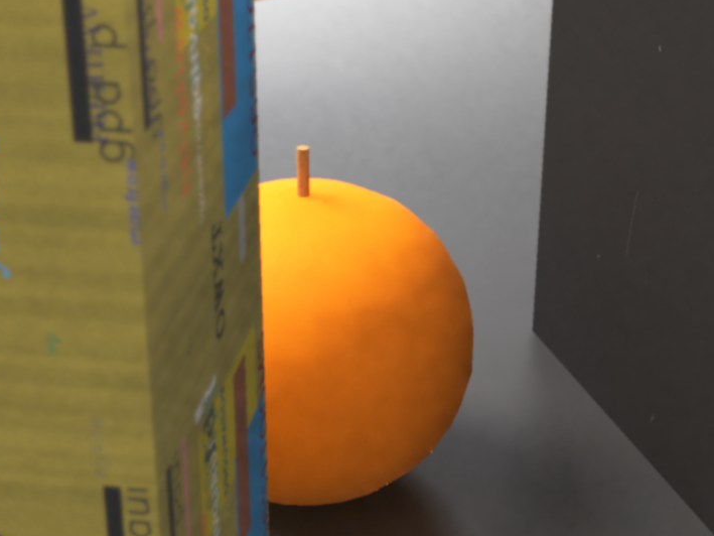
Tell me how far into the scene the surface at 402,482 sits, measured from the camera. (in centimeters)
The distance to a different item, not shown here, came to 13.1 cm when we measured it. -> About 31.7 cm.
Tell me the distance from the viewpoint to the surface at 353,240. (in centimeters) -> I'd say 28.2 cm.
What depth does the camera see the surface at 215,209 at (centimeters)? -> 18.5 cm or so.
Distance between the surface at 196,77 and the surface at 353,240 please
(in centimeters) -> I get 11.3 cm.
